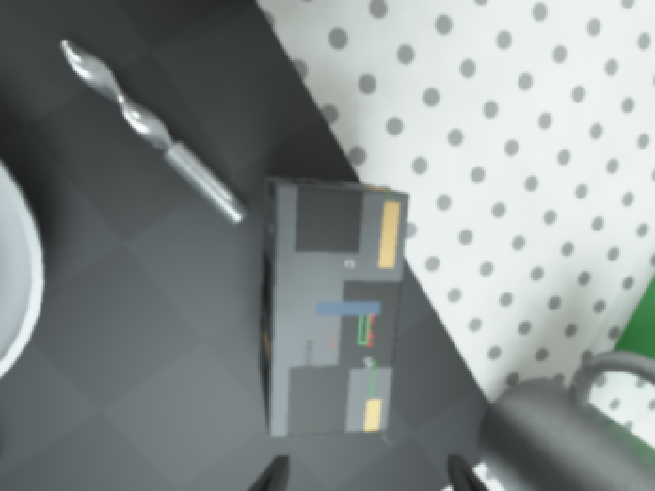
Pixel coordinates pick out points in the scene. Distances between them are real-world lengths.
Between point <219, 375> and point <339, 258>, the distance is 9.9 cm.
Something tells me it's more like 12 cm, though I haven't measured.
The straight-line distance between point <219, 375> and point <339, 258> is 9.9 cm.
